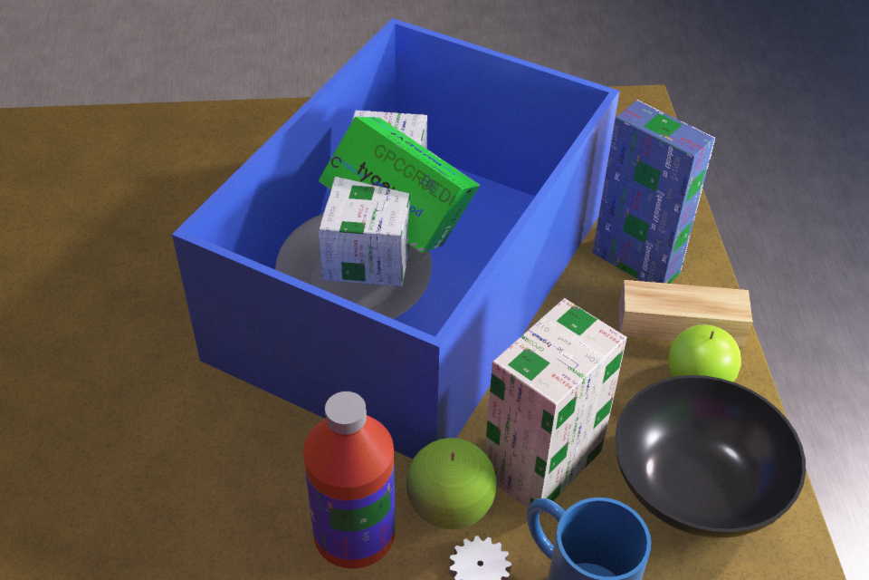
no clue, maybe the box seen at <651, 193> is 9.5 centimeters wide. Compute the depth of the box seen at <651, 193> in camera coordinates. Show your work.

True span ≈ 9.4 cm
Edge pixels: (604, 181), (697, 205)
Apparent span = √((697 − 604)² + (205 − 181)²) = 96 px
Focal length ≈ 1090 px
Distance from the camera = focal length × true span / apparent span = 1090 × 9.4 / 96 = 106.7 cm
